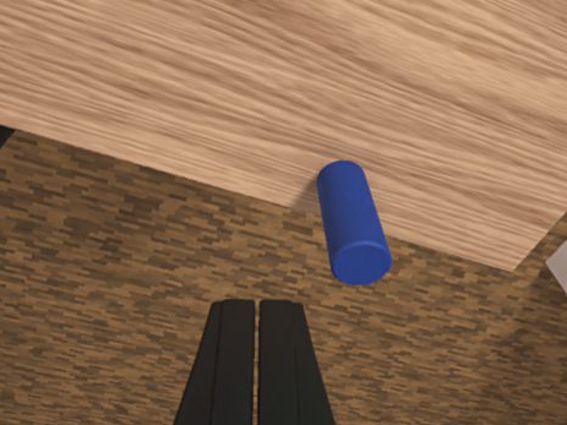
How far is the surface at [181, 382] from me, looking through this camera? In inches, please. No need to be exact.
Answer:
69
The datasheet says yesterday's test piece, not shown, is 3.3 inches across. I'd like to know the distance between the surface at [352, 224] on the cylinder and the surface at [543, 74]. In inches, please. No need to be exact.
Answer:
4
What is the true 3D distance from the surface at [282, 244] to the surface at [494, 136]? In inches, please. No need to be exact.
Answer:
46
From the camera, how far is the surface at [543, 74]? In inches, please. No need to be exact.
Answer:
7
